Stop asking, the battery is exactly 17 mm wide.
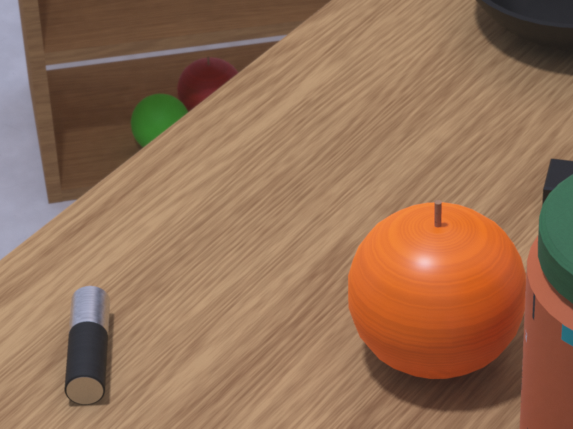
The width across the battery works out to 17 mm.
